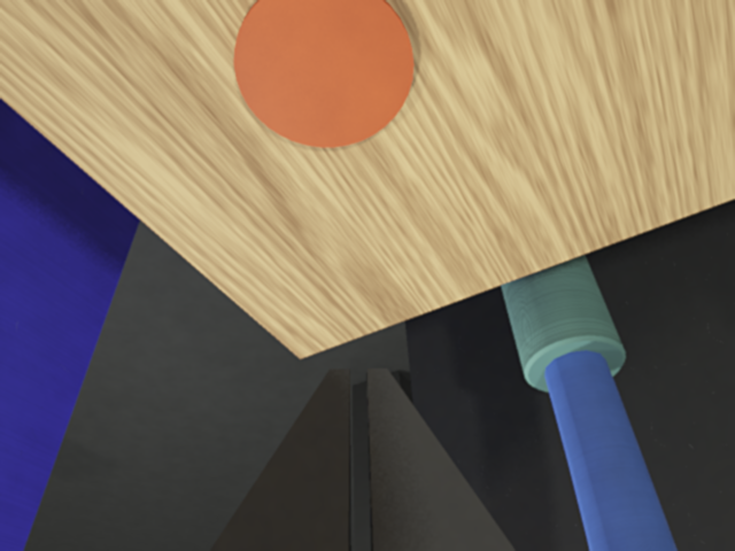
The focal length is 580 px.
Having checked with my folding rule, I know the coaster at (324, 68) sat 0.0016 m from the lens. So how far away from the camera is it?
Roughly 0.322 m. The 0.0016 m figure must have the wrong number or unit.

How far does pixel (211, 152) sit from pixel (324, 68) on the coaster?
Roughly 0.093 m.

